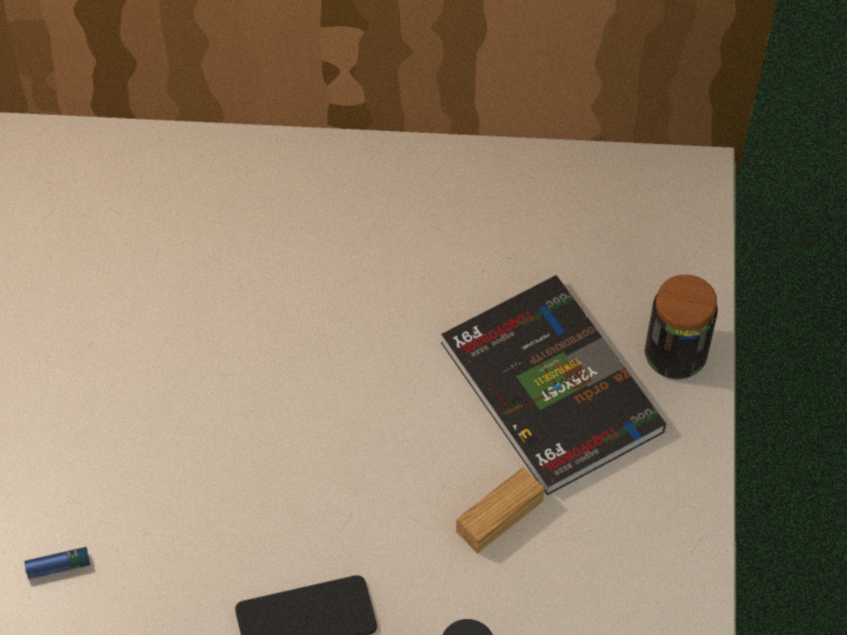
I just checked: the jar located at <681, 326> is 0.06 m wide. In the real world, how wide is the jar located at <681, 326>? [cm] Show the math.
Physical size: about 6.0 cm (from the question)
There's nothing to calculate: the width is 6.0 cm.
